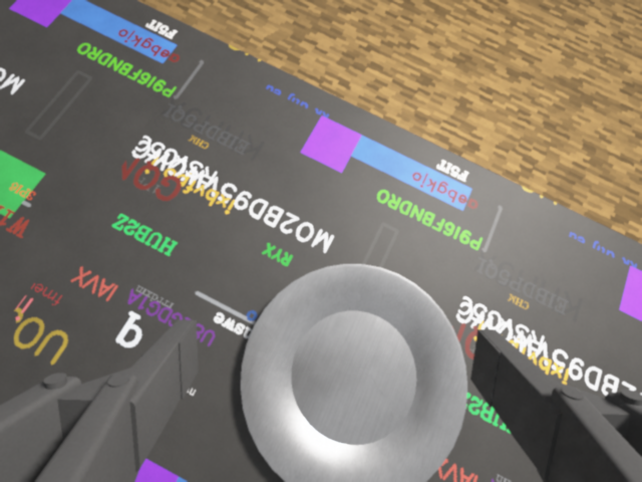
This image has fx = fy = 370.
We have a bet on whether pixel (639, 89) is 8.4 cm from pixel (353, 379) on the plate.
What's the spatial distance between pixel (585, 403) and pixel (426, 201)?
about 33.7 cm
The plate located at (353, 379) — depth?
about 35.2 cm
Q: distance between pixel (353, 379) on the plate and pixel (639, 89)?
about 187.1 cm
